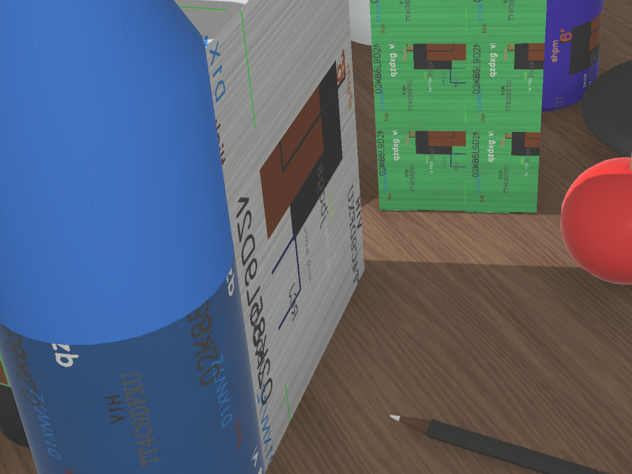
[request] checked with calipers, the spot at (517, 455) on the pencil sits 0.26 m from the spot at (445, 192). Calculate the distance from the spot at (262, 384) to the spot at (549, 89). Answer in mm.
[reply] Straight line: 443 millimeters.
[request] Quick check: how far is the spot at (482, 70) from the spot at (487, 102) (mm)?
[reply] I get 26 millimeters.
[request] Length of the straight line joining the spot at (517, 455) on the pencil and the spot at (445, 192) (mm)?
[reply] From what you told me, 260 millimeters.
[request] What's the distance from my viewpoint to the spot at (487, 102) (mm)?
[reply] It's 783 millimeters away.
